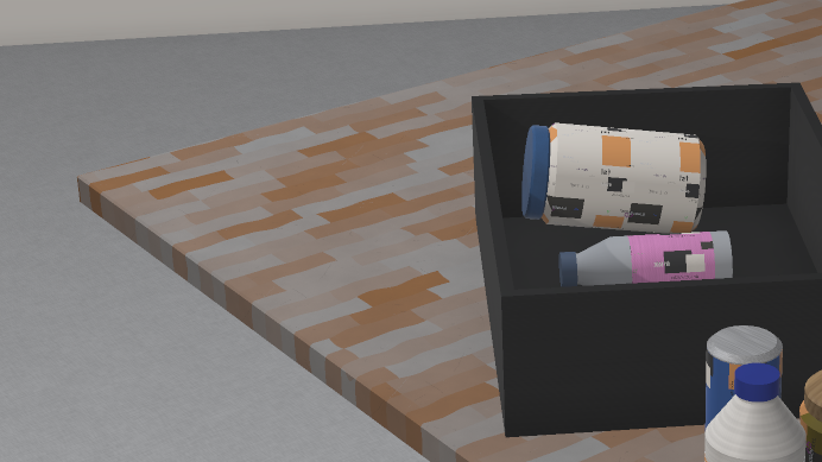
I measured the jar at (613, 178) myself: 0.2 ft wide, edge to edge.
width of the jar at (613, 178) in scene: 0.2 ft
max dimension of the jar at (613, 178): 0.4 ft
